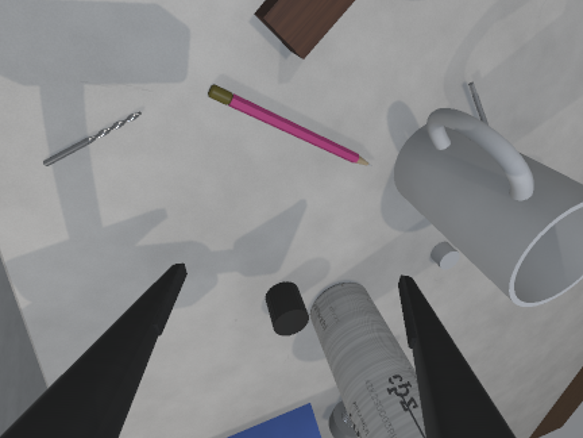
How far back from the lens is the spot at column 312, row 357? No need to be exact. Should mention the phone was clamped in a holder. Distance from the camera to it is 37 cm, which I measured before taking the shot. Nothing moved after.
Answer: 37 cm
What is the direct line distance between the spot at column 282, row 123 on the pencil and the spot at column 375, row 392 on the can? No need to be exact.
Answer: 19 cm
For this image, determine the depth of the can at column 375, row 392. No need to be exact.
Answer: 24 cm
